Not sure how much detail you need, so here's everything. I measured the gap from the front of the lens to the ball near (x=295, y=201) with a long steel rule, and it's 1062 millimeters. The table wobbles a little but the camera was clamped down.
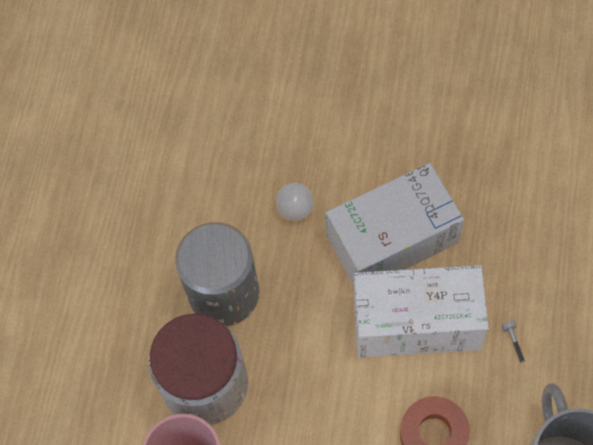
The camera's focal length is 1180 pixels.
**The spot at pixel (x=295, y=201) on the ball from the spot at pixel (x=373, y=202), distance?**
75 millimeters

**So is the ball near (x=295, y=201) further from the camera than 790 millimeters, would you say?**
yes

